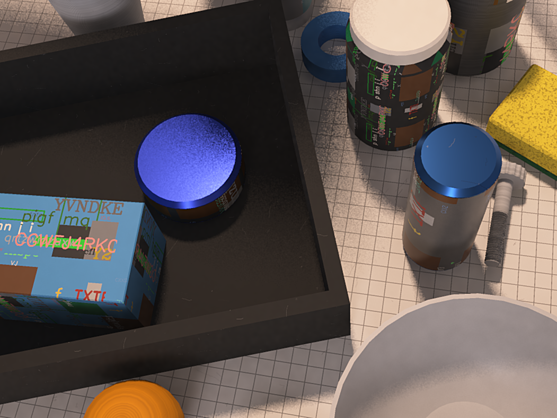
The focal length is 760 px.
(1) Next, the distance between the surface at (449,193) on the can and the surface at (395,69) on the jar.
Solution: Close to 10.7 centimetres.
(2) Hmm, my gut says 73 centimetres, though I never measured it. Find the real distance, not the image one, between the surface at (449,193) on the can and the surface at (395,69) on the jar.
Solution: About 10.7 centimetres, straight-line.
